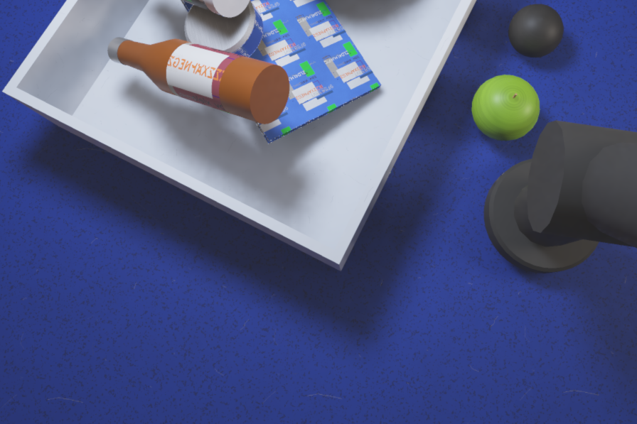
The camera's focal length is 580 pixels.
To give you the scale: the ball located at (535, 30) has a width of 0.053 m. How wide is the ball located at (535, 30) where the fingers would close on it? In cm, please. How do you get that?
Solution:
Physical span ≈ 5.3 cm (from the question)
Answer: 5.3 cm
